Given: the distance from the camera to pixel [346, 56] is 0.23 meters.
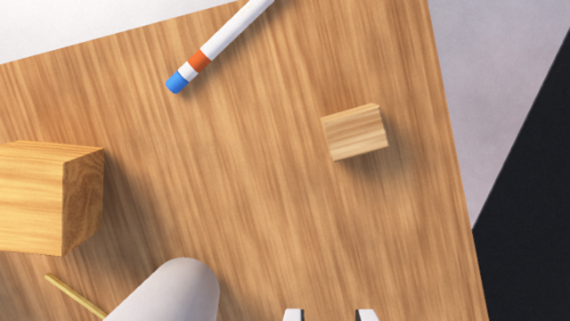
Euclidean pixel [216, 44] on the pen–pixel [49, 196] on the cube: 0.1 meters
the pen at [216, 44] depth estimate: 0.22 meters
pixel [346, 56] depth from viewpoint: 0.23 meters
